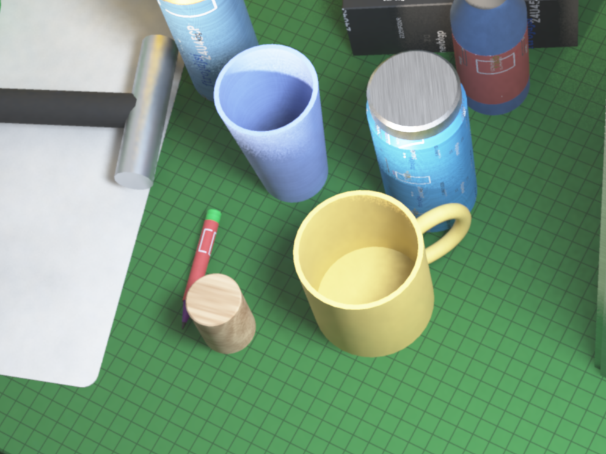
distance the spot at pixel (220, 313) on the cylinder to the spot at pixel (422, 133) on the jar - 175 mm
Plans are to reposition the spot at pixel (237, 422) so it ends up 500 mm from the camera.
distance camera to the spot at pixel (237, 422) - 964 mm
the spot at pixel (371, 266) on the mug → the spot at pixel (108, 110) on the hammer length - 218 mm
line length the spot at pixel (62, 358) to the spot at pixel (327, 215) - 208 mm
